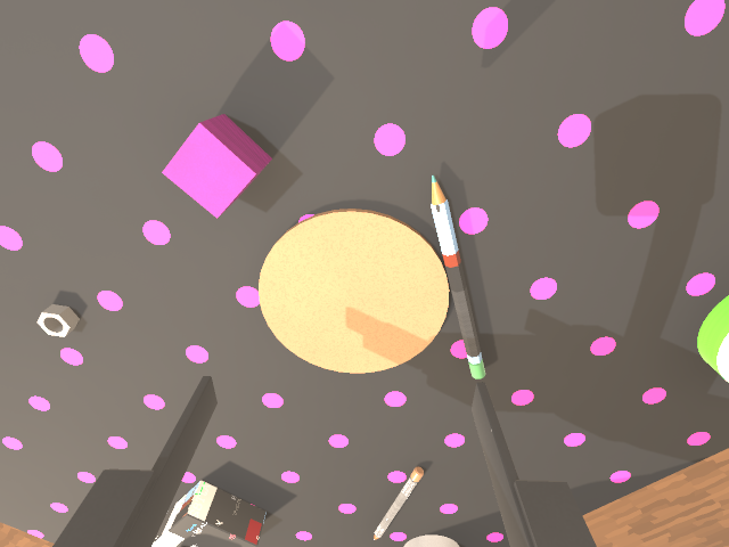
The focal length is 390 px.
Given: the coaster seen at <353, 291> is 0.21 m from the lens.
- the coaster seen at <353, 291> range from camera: 0.21 m
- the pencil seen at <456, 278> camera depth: 0.2 m
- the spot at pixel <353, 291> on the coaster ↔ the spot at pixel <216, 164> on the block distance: 0.092 m
